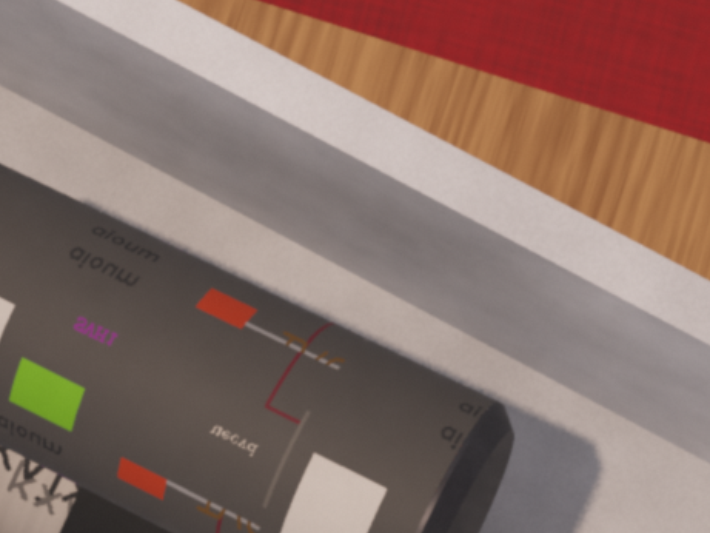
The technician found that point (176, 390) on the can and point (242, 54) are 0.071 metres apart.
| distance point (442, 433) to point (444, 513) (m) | 0.016 |
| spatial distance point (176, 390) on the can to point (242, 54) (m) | 0.071 |
